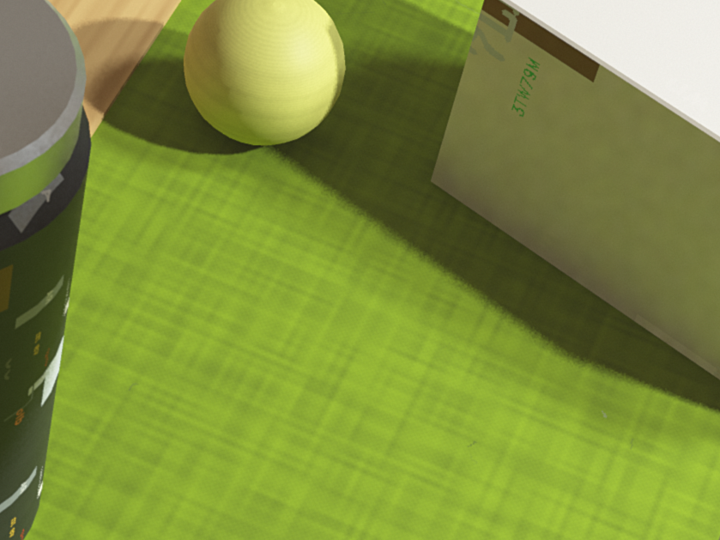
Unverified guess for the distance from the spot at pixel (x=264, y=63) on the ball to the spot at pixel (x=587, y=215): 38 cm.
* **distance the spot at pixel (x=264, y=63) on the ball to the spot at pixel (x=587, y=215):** 9.2 cm
